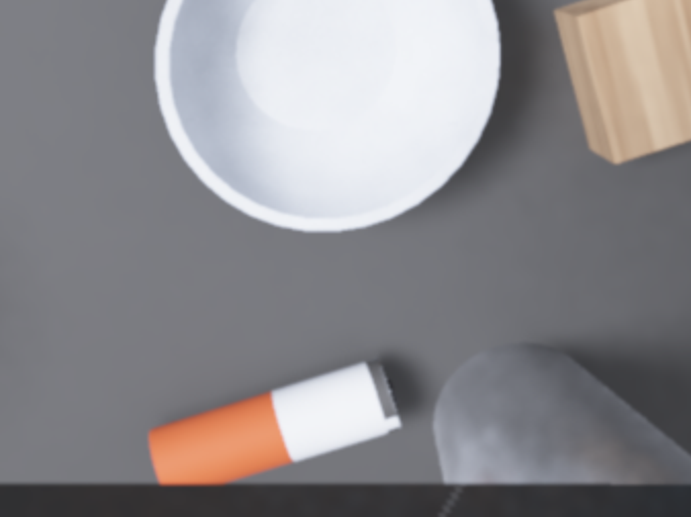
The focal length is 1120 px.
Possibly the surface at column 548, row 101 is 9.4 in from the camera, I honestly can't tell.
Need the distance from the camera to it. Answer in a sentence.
The camera depth at the surface at column 548, row 101 is 12.6 in.
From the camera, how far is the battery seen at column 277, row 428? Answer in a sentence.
The z-distance from the camera to the battery seen at column 277, row 428 is 12.6 in.
